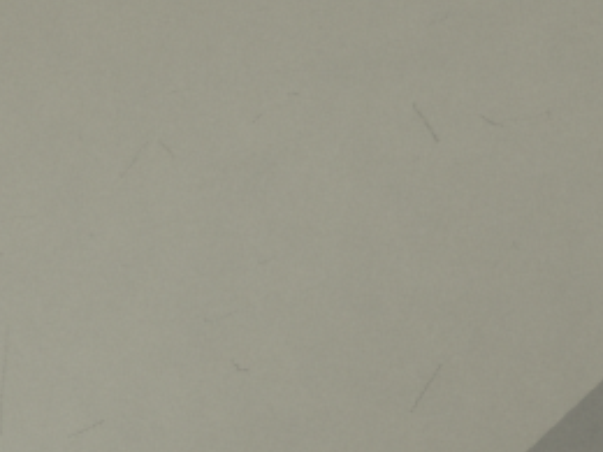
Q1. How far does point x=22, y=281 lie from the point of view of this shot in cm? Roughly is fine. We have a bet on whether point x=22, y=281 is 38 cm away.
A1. 33 cm

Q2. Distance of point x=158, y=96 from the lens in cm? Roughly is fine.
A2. 37 cm

